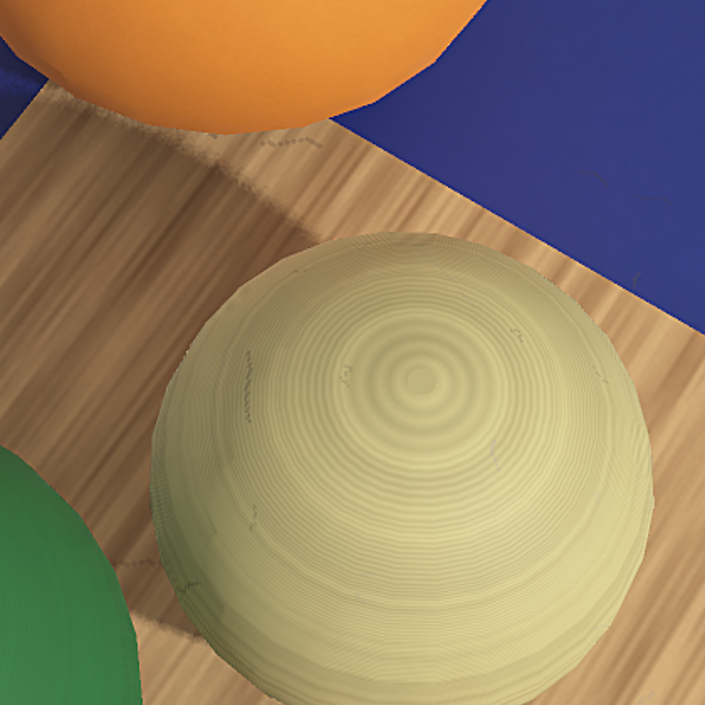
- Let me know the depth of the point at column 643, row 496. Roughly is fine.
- About 26 cm.
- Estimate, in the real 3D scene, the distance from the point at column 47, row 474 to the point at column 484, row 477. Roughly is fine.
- About 8 cm.
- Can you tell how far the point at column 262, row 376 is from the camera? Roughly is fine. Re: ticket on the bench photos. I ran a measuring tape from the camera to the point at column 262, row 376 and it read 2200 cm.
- That 2200 cm doesn't fit this picture. I'd estimate 25 cm.
